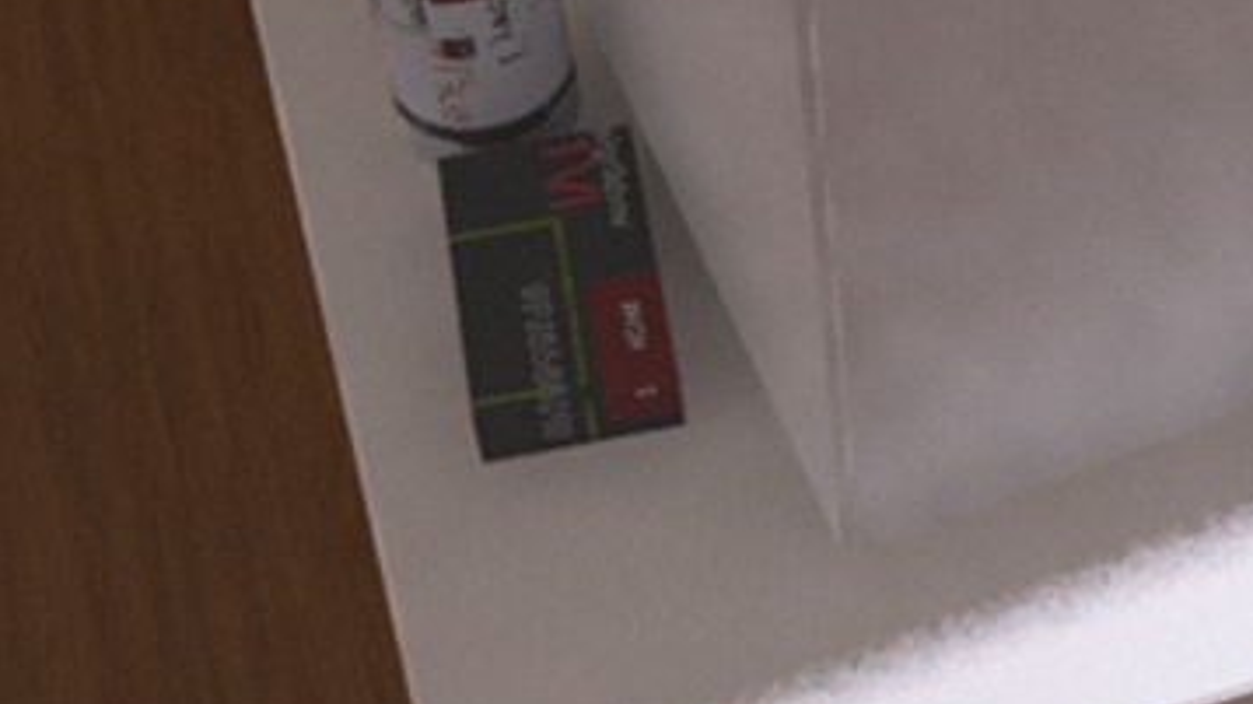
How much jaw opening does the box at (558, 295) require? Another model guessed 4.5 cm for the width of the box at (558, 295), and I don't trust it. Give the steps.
Depth ≈ 85.9 cm
Edges: (458, 311), (654, 273)
Apparent size = √((654 - 458)² + (311 - 273)²) = 200 px
Focal length ≈ 3000 px
Actual size = depth × apparent size / focal length = 85.9 × 200 / 3000 = 5.7 cm
